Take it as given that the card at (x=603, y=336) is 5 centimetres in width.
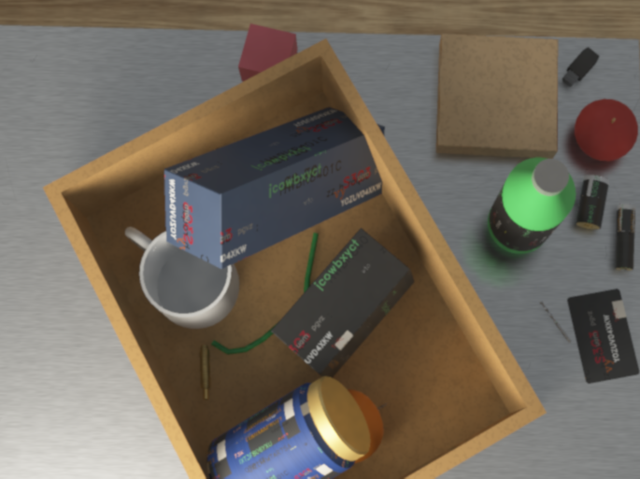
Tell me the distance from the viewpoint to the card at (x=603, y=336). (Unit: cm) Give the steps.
Real size = 5.0 cm (given)
Edge pixels: (576, 342), (629, 330)
Apparent size = √((629 − 576)² + (342 − 330)²) = 54 px
Focal length ≈ 1240 px
Distance from the camera = focal length × real size ÷ apparent size = 1240 × 5.0 ÷ 54 = 114.8 cm
